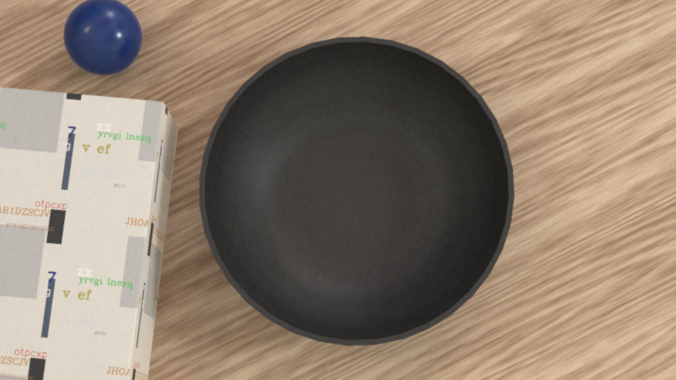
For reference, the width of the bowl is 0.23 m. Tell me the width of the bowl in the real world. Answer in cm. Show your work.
Physical size = 23.0 cm (from the question)
There's nothing to calculate: the width is 23.0 cm.
